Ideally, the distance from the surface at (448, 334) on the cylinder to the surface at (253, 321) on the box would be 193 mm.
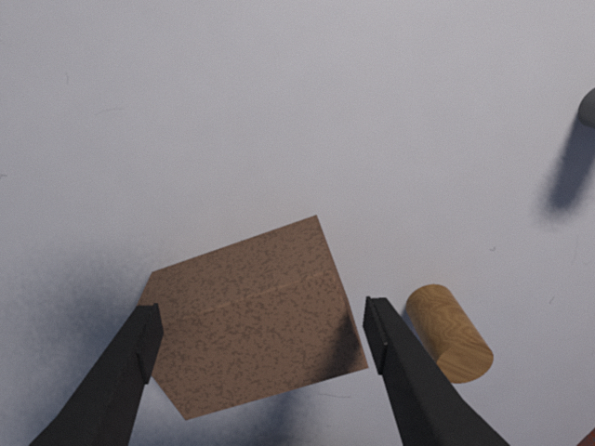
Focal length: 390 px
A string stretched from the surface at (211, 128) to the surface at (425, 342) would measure 161 mm.
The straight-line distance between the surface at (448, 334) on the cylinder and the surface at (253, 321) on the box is 104 mm.
